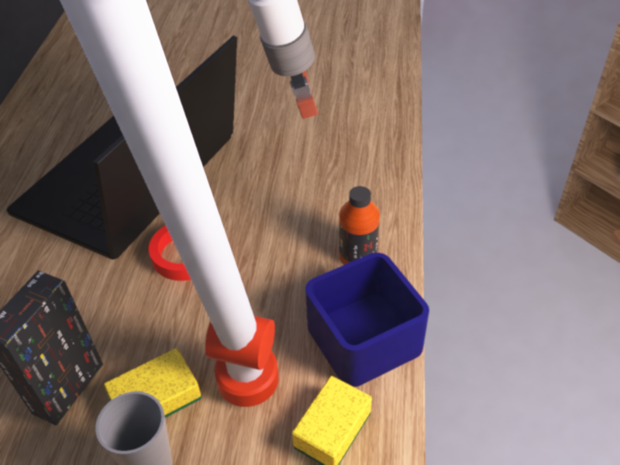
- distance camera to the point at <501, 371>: 76.5 inches
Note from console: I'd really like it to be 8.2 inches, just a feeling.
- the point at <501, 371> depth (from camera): 76.5 inches
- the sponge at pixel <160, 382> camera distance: 33.6 inches
